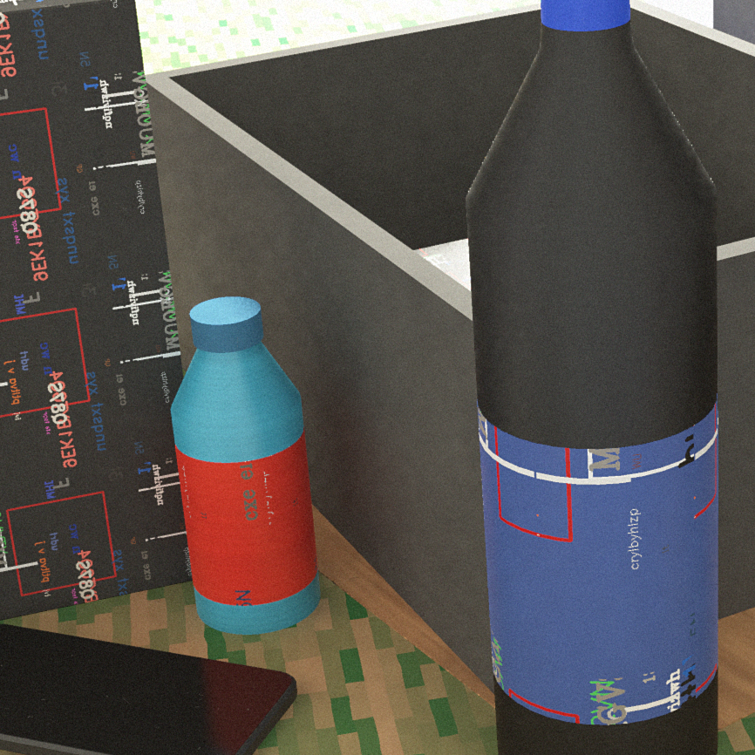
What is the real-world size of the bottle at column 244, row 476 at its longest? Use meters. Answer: about 0.151 m
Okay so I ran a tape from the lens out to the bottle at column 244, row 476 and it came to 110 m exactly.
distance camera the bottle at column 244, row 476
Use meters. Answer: 110 m can't be right. It looks like about 0.843 m.
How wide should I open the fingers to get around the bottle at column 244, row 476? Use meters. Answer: about 0.055 m
